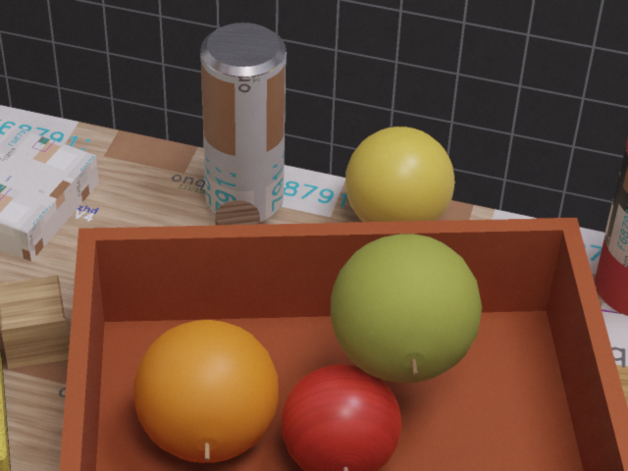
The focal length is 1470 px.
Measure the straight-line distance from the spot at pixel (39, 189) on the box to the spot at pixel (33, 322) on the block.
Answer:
About 12.7 cm
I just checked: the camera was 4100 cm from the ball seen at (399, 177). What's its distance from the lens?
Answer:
4100 cm can't be right. It looks like about 93.3 cm.
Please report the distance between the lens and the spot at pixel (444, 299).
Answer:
About 77.6 cm
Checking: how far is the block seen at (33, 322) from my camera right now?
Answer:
About 87 cm
